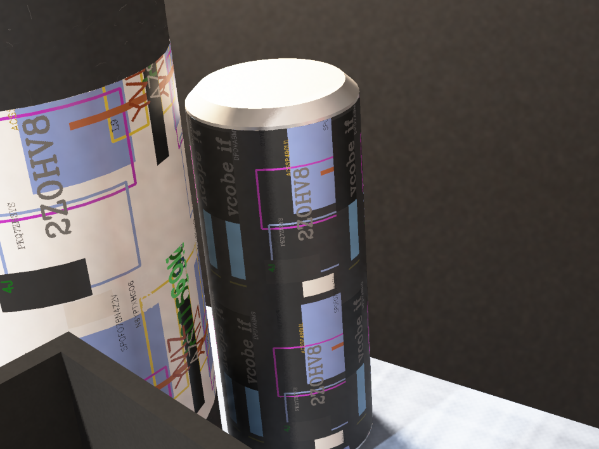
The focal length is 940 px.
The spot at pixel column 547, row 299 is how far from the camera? 532mm
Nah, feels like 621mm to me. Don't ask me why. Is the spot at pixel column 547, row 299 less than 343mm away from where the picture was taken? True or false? false
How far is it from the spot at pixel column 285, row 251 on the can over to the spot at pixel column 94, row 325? 63mm
